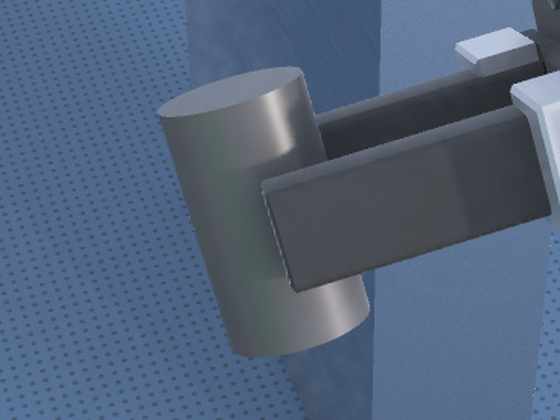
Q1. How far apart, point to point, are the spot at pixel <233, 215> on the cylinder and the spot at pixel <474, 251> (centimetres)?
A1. 129.4 cm.

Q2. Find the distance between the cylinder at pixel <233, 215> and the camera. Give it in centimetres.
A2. 35.9 cm.

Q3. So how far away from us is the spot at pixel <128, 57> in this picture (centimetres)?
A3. 251.4 cm.

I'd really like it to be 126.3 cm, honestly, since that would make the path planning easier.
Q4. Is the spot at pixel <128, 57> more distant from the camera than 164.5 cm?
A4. Yep.

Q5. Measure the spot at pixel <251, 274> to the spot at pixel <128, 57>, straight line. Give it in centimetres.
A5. 217.2 cm.

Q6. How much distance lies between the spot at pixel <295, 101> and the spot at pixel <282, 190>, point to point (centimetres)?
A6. 2.3 cm.

